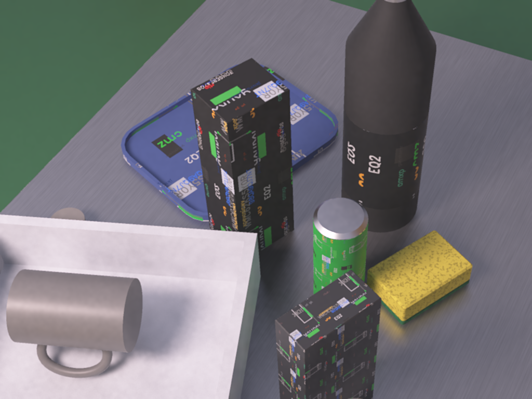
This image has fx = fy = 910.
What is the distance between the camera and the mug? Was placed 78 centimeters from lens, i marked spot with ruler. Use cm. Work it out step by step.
Distance = 78.0 cm (from the question)
Answer: 78.0 cm
